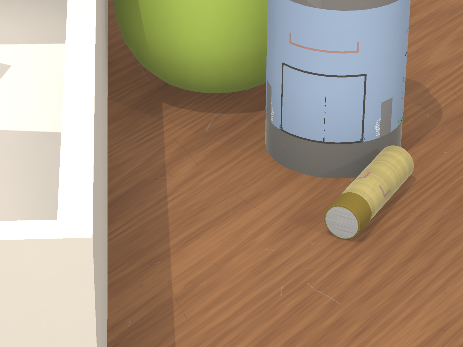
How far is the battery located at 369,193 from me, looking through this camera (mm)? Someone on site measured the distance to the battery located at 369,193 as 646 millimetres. 646
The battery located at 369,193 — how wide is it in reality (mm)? 14
